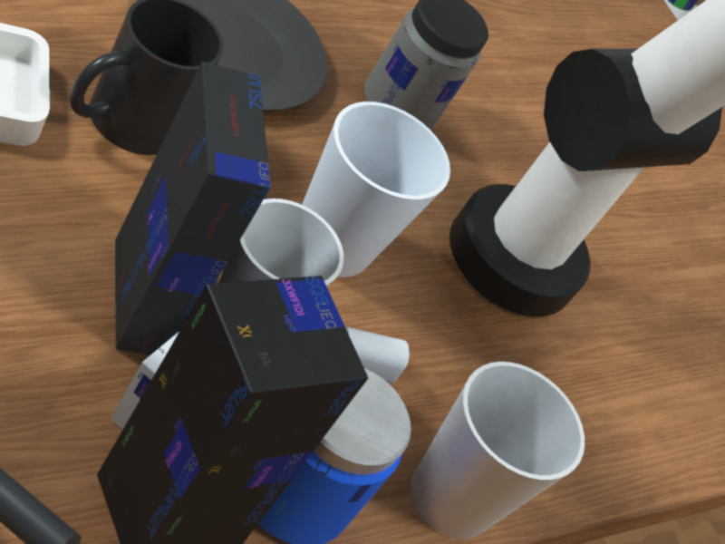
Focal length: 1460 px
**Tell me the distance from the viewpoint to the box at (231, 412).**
Depth: 745mm.

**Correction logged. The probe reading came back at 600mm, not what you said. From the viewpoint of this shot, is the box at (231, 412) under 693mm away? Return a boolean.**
true

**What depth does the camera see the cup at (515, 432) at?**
The camera is 796mm from the cup at (515, 432).

